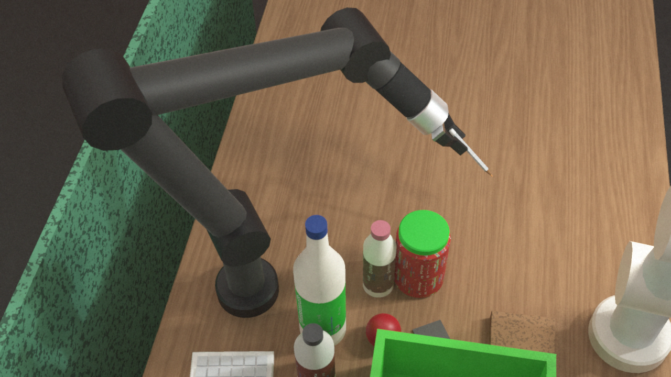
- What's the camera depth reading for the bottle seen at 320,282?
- ~1.17 meters.
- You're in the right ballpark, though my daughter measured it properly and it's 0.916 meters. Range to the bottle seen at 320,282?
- 0.916 meters.
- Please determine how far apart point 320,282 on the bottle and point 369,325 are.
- ~0.134 meters.
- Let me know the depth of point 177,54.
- ~1.422 meters.
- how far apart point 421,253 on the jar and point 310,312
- ~0.153 meters.
